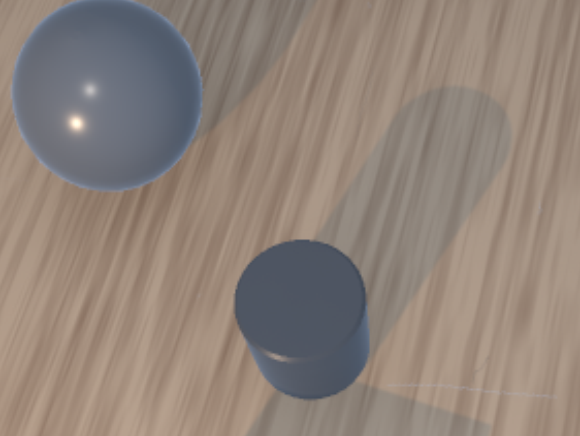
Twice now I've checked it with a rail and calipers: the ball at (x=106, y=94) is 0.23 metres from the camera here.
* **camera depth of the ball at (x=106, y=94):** 0.23 metres.
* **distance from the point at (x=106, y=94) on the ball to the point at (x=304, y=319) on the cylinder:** 0.081 metres.
